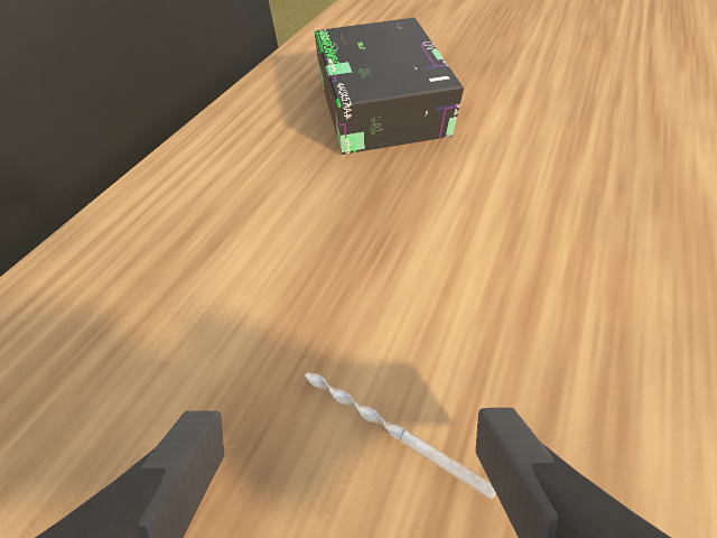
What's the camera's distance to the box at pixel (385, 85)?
14.6 cm
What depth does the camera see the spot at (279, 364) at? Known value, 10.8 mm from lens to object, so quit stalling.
About 10.8 cm, going by the photo. Is 10.8 mm a typo?
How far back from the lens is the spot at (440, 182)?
14.9 cm
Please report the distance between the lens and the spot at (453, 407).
9.9 cm
